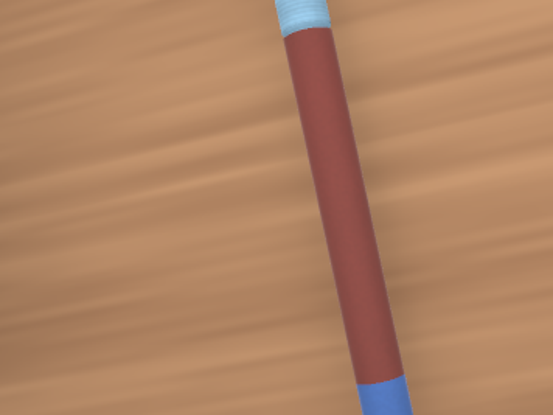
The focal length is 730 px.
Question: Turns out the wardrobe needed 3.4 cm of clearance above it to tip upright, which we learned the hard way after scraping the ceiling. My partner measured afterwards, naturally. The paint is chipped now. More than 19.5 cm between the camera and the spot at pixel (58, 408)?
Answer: No

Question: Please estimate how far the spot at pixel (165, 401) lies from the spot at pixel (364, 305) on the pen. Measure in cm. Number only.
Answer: 4.1

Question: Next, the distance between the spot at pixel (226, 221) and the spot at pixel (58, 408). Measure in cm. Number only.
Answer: 4.5

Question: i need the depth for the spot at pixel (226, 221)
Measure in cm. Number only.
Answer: 12.3

